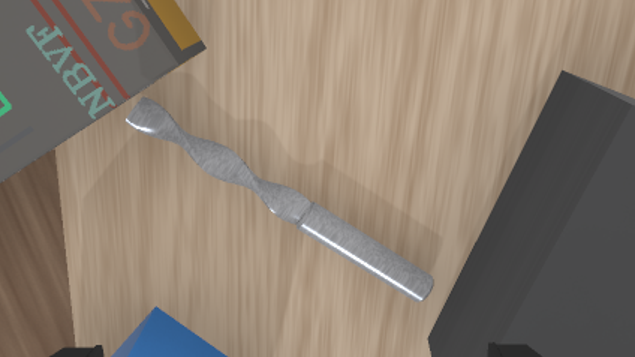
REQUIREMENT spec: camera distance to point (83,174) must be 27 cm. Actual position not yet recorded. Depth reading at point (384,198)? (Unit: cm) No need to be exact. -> 20
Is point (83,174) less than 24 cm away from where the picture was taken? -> Yes
